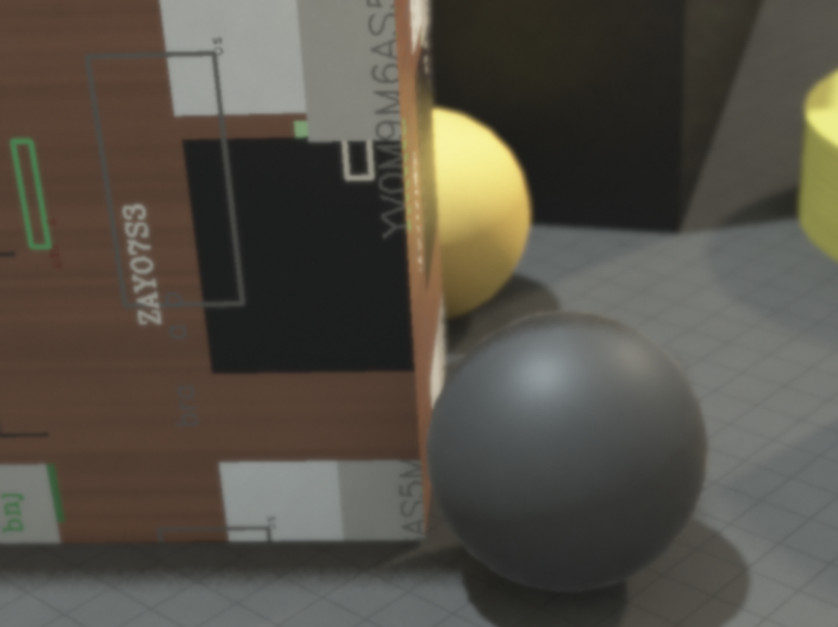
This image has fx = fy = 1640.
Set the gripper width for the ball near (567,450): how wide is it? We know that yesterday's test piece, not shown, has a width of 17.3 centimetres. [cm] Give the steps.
Distance from the camera ≈ 22.5 cm
Opposite edges: (426, 451), (706, 451)
Span in pixels = 706 - 426 = 280 px
True span = distance from the camera × span in pixels / focal length = 22.5 × 280 / 1640 = 3.8 cm
